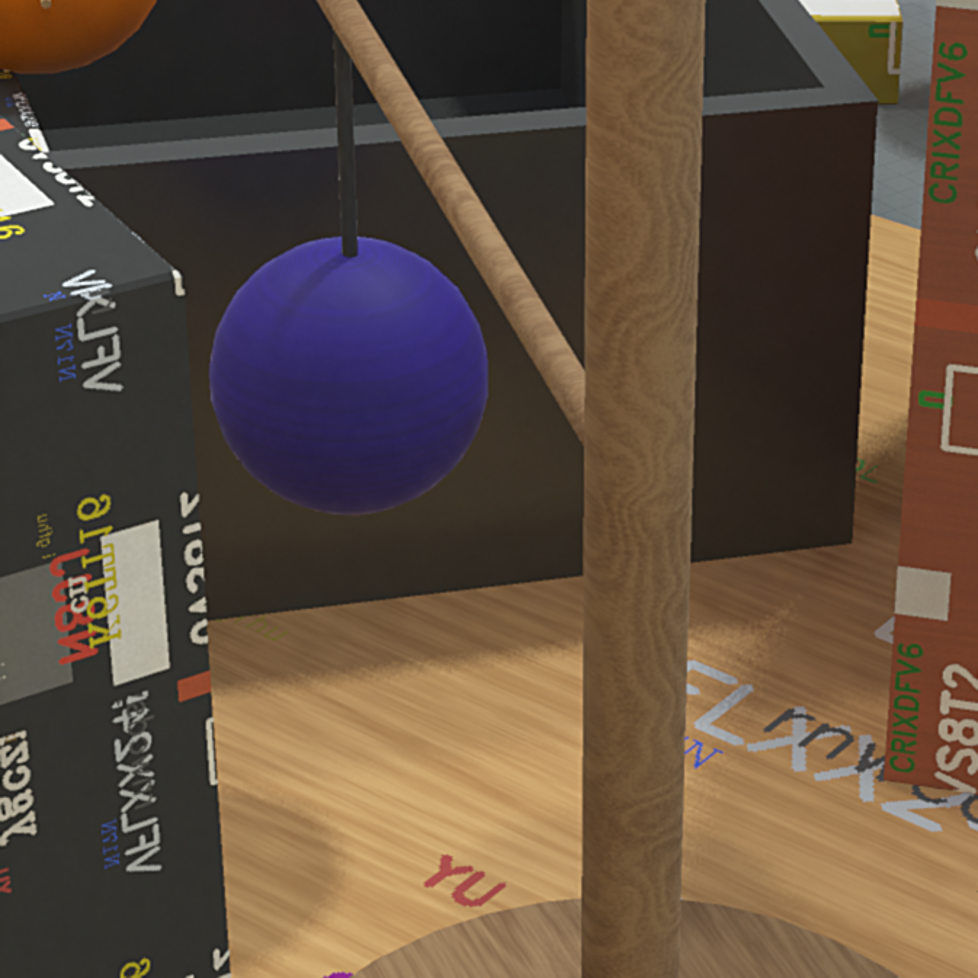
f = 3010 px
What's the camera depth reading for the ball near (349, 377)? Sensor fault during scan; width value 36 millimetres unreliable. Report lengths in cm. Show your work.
Real span: about 5.5 cm
Opposite edges: (209, 375), (487, 375)
Apparent span = 487 - 209 = 278 px
Distance from the camera = focal length * real span / apparent span = 3010 * 5.5 / 278 = 59.6 cm
